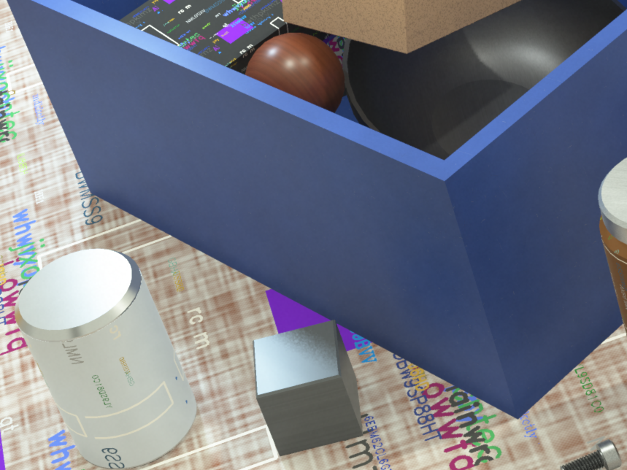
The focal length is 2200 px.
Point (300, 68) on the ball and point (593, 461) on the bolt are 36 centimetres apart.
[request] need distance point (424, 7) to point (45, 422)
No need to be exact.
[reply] 40 centimetres
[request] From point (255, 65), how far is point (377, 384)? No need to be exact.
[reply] 25 centimetres
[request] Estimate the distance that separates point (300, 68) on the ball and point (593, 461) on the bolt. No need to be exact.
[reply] 36 centimetres
